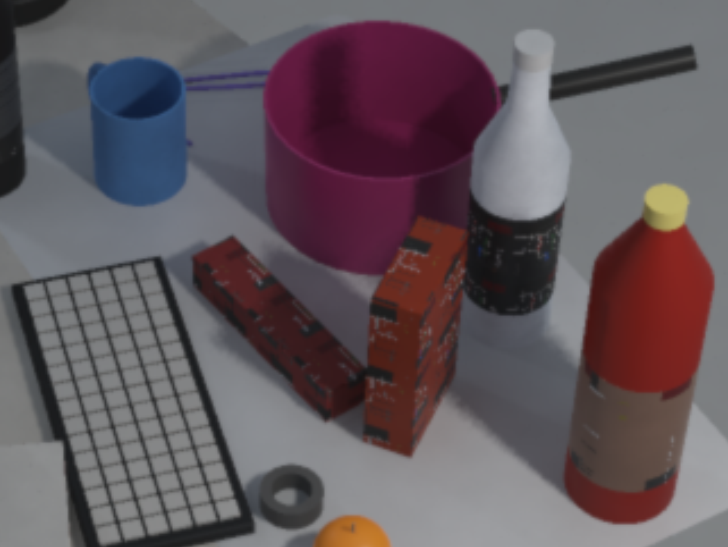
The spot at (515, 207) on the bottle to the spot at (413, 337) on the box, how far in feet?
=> 0.5 ft
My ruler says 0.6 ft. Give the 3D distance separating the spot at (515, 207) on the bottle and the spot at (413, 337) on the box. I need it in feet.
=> 0.6 ft
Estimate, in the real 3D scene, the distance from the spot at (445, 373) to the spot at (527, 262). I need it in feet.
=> 0.5 ft
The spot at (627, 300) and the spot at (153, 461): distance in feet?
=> 1.7 ft
